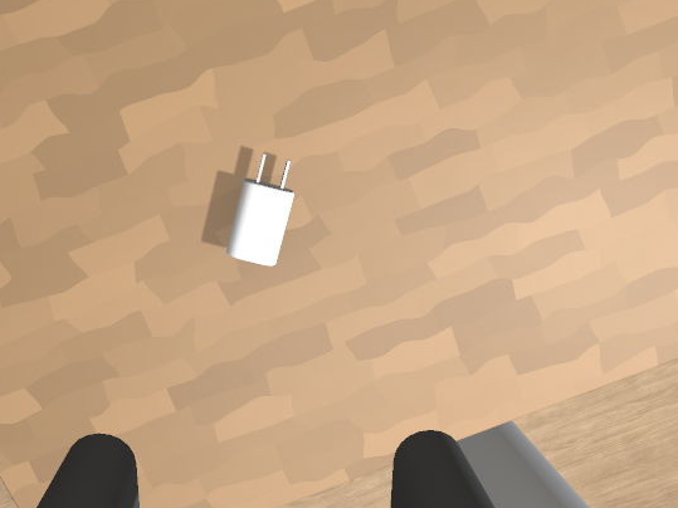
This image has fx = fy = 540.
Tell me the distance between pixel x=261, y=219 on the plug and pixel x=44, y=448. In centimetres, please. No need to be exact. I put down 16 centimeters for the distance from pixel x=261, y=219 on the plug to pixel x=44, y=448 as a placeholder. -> 19 centimeters
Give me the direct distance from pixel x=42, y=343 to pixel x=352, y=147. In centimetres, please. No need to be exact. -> 20 centimeters
